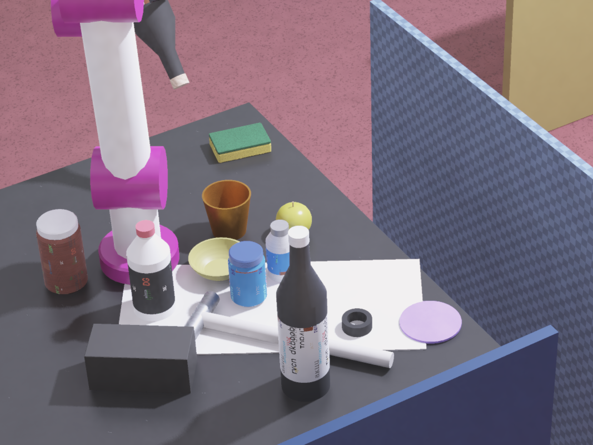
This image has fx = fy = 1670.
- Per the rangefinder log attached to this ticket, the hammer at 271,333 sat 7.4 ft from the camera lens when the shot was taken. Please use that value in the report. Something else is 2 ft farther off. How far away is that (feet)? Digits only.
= 9.4
